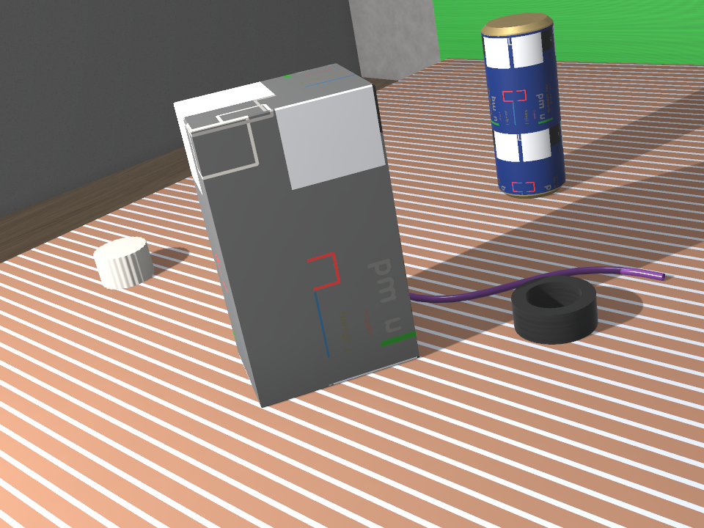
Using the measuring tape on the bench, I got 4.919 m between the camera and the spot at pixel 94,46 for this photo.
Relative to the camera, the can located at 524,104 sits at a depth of 0.904 m.
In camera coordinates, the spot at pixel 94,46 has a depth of 4.919 m.
